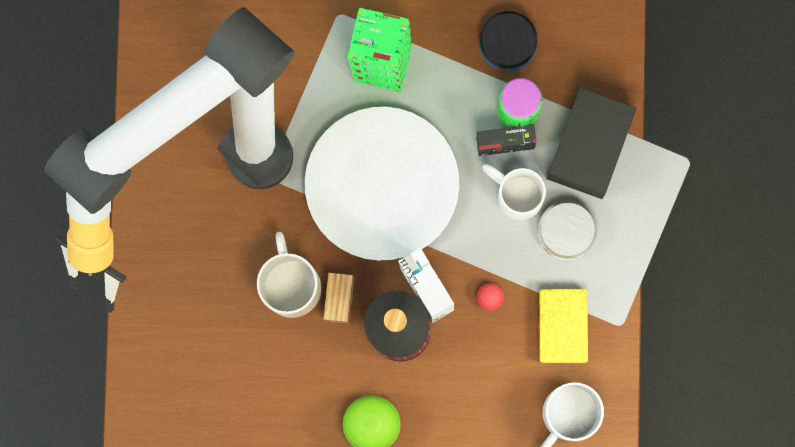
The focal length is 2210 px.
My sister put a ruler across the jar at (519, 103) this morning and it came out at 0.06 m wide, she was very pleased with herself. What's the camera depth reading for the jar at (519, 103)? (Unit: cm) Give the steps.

Real size = 6.0 cm (as stated)
Opposite edges: (498, 102), (541, 102)
Size in pixels = 541 - 498 = 43 px
Distance = focal length * real size / size in pixels = 2210 * 6.0 / 43 = 308.4 cm
